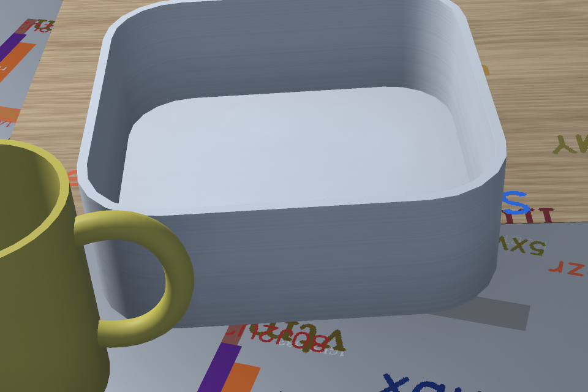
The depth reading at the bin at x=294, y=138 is 20.2 inches.
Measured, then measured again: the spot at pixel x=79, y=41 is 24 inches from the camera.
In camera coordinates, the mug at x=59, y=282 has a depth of 14 inches.
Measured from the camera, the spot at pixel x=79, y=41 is 24 inches away.
